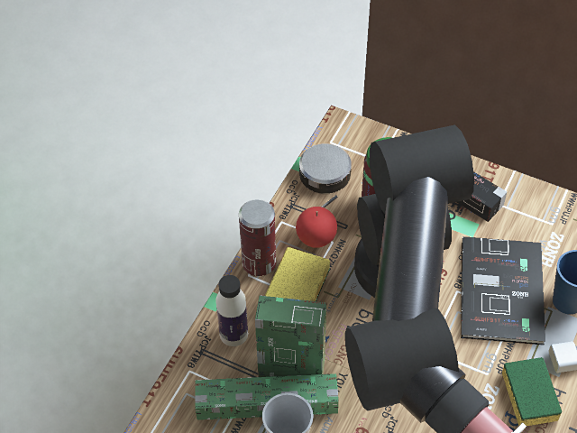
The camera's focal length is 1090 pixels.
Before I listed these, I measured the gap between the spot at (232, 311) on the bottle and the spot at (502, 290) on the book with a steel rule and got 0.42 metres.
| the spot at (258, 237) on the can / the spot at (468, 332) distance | 0.34 metres |
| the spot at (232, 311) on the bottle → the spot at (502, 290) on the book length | 0.42 metres |
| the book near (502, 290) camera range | 1.65 metres |
